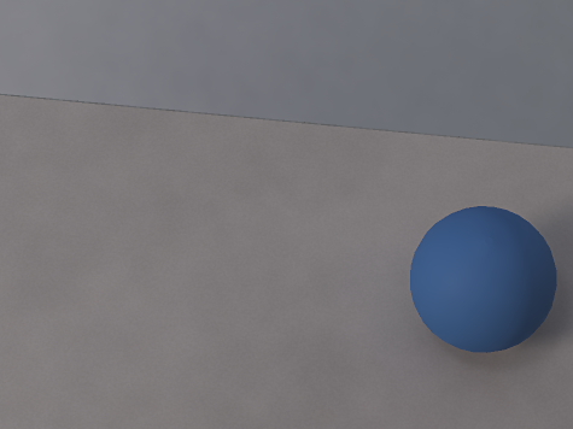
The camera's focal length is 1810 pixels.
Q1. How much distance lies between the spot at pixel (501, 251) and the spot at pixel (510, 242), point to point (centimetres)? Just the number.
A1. 0.4

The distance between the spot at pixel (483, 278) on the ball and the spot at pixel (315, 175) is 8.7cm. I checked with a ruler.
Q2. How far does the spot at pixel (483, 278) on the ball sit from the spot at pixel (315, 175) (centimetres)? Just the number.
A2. 8.7

